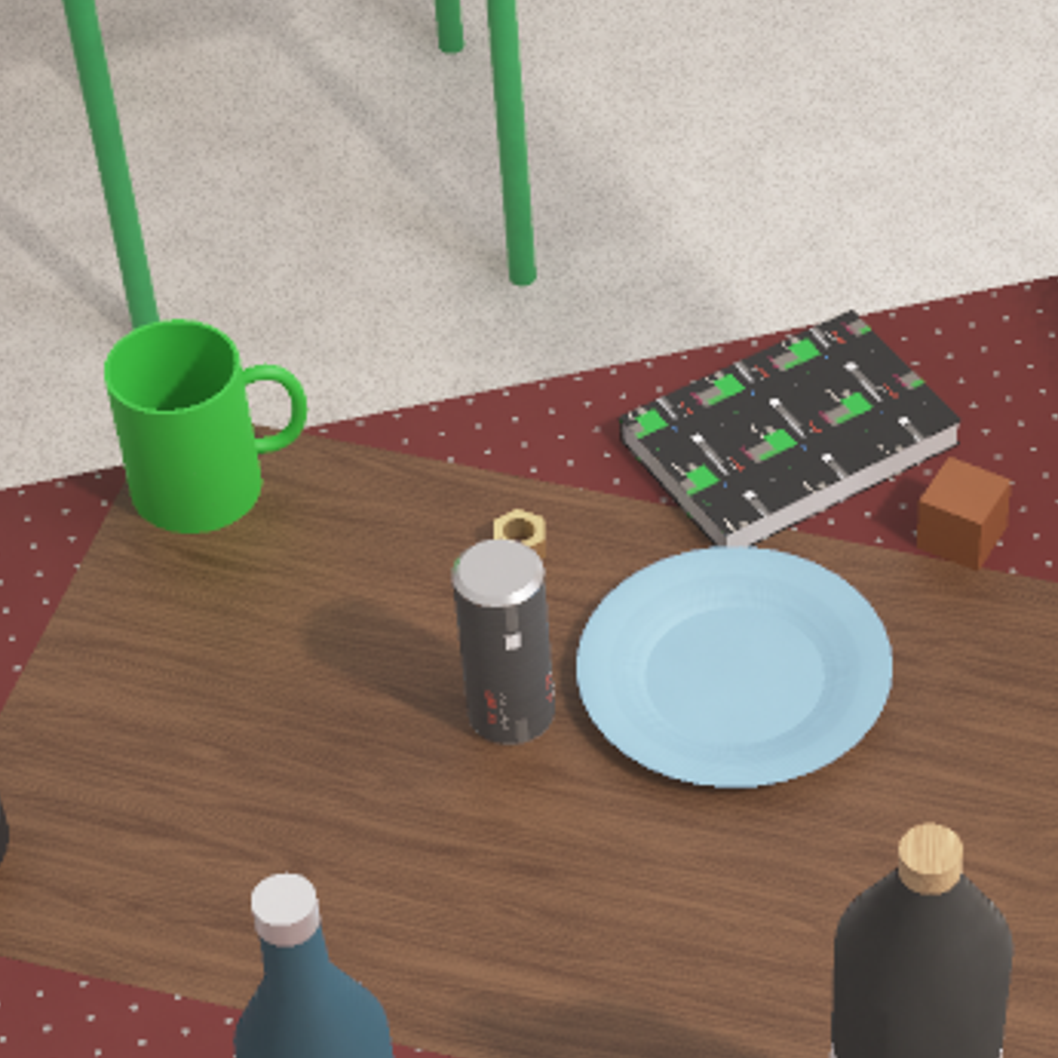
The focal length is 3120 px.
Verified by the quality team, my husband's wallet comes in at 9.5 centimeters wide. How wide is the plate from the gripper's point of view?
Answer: That'd be about 19 centimeters.
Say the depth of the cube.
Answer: 197 centimeters.
